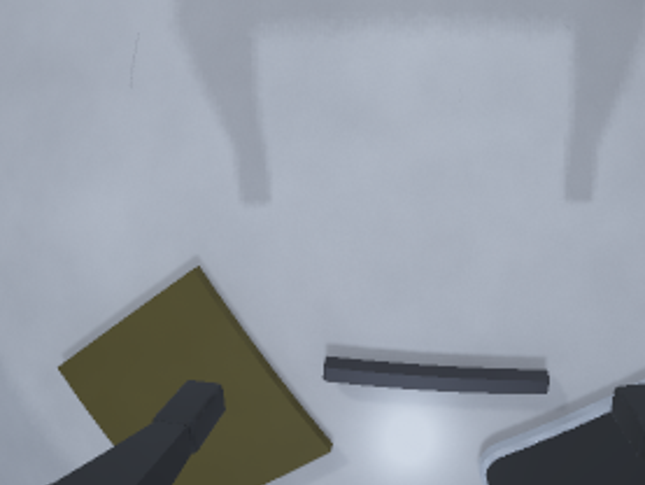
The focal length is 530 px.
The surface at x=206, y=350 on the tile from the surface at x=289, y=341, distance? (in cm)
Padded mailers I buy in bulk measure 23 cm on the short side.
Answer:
2.9 cm
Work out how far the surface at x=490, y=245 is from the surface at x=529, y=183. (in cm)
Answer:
2.4 cm
